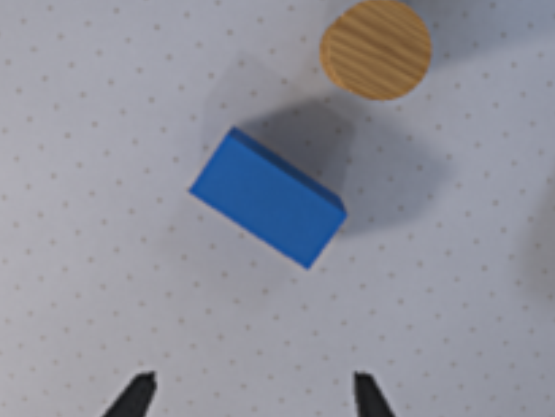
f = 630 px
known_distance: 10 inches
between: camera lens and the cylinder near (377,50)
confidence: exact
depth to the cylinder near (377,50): 10 inches
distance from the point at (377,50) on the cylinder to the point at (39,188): 8.3 inches
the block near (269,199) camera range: 12 inches
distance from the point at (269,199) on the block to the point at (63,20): 6.1 inches
